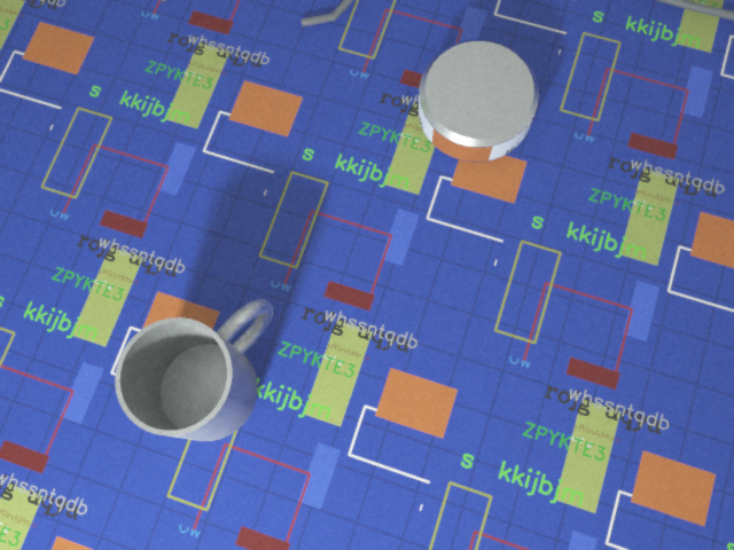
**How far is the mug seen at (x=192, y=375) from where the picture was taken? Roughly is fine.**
About 52 cm

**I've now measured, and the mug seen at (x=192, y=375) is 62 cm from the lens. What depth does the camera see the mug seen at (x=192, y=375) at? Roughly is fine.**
62 cm

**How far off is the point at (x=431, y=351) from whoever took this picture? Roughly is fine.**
About 62 cm

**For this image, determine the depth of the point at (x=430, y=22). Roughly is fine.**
About 70 cm

